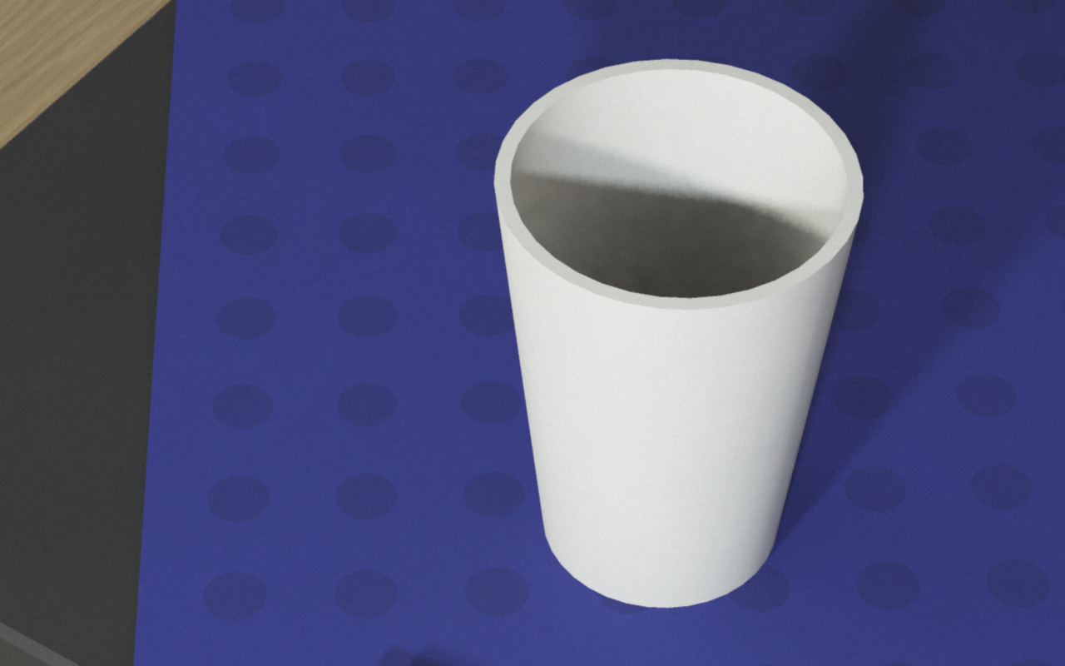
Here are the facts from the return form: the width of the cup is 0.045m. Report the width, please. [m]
0.045 m

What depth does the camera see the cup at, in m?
0.47 m

